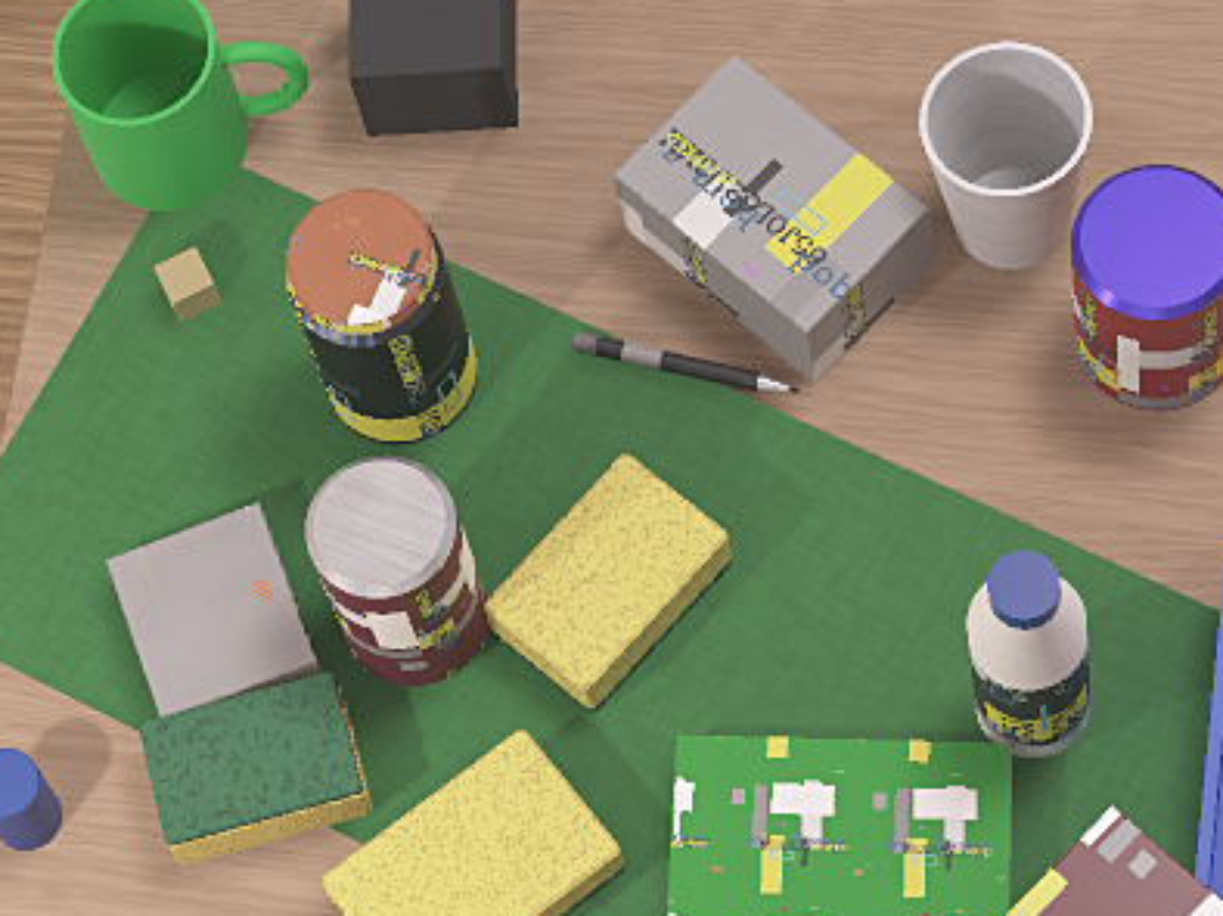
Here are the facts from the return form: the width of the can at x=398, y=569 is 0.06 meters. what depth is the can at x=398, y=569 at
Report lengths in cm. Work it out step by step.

Physical size ≈ 6.0 cm (your figure)
Opposite edges: (331, 595), (465, 546)
Size in the image = √((465 − 331)² + (595 − 546)²) = 143 px
Focal length ≈ 4910 px
Depth = focal length × physical size ÷ size in the image = 4910 × 6.0 ÷ 143 = 206.0 cm
